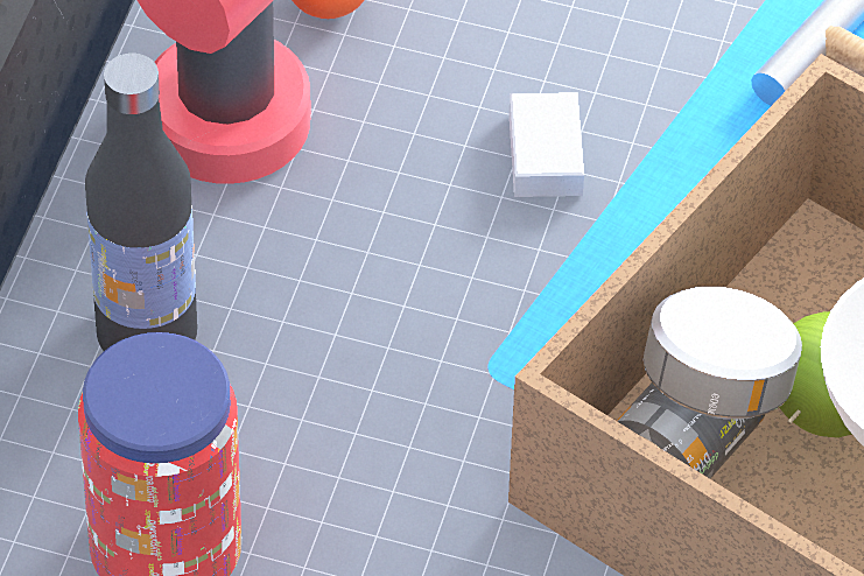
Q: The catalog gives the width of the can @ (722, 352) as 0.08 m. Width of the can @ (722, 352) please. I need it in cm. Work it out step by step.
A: Physical size = 8.0 cm (as stated)
No estimate is needed, so the answer is 8.0 cm.
